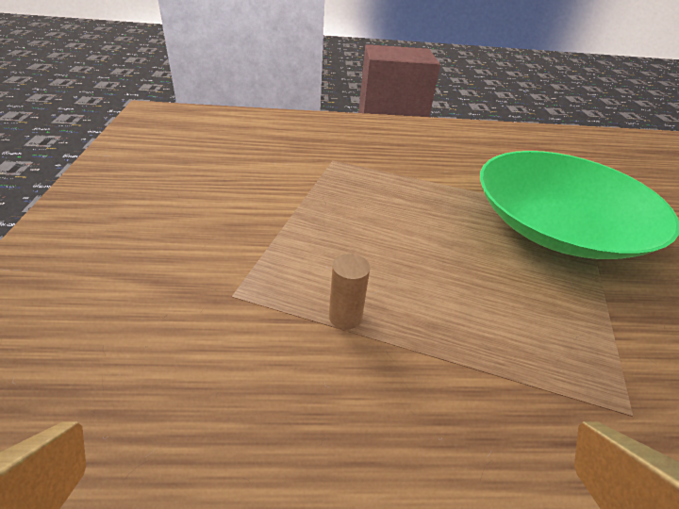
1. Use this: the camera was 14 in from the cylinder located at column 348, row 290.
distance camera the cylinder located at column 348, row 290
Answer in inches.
14
